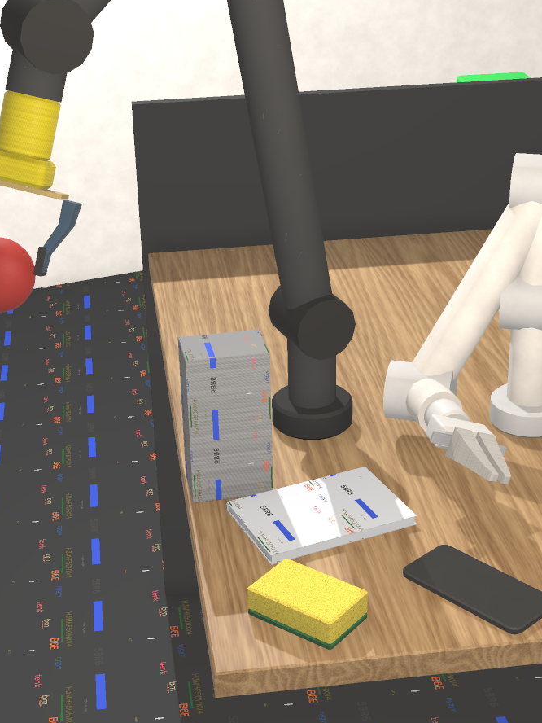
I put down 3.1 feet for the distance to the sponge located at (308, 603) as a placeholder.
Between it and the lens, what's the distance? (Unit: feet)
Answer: 4.2 feet
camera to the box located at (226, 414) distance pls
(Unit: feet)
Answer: 4.8 feet
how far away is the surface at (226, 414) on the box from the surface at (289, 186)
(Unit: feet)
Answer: 0.9 feet
